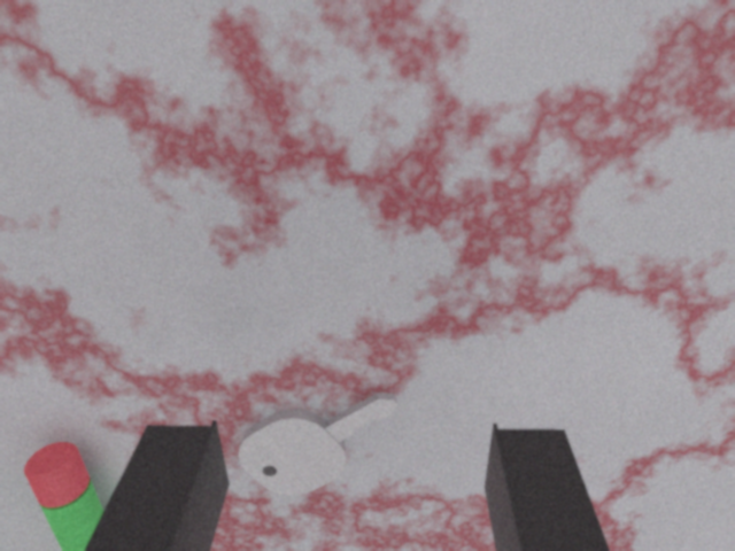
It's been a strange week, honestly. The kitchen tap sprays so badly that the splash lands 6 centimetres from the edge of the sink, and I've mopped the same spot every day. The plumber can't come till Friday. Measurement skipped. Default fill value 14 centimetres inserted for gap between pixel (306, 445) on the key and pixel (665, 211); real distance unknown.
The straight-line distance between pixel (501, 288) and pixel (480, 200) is 2 centimetres.
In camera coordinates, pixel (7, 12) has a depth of 10 centimetres.
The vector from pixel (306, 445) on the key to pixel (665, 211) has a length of 10 centimetres.
